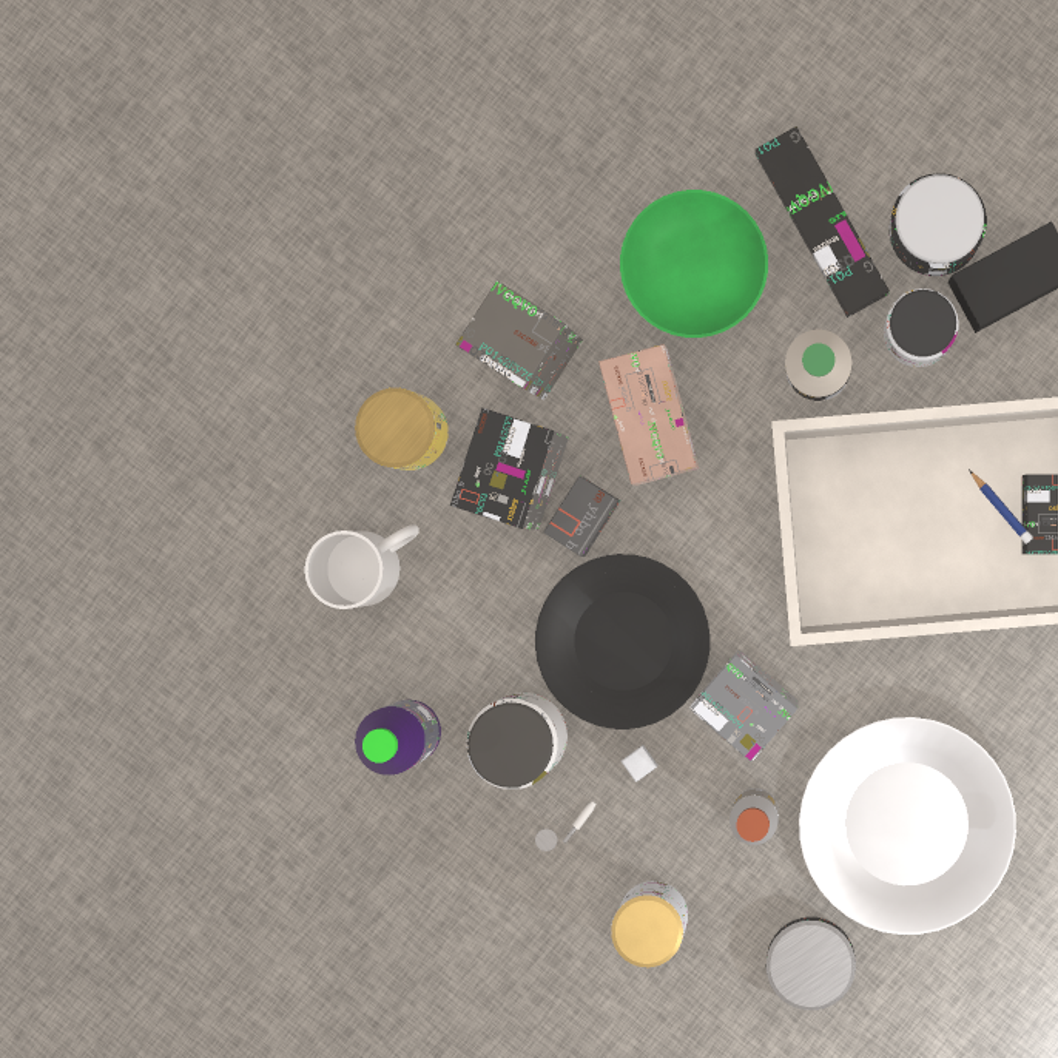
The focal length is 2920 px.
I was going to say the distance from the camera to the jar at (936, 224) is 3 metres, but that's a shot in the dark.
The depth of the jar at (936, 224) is 2.7 metres.
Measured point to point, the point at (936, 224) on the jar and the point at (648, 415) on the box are 0.3 metres apart.
